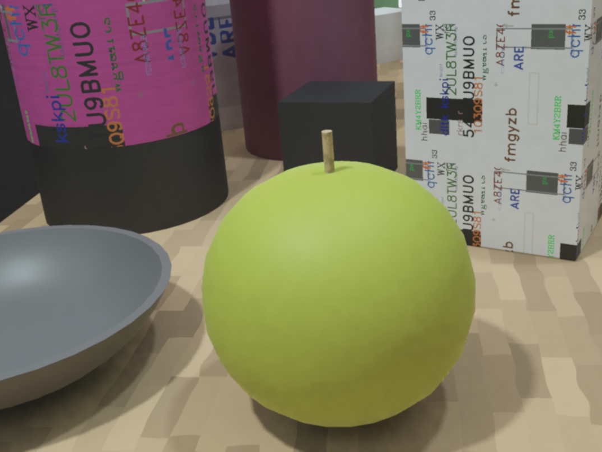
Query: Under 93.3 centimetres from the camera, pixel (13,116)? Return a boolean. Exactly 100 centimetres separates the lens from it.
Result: False
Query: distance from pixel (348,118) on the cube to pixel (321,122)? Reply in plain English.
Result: Between pixel (348,118) on the cube and pixel (321,122), the distance is 1.6 centimetres.
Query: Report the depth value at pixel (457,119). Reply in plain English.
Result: Pixel (457,119) sits 33.9 centimetres from the camera.
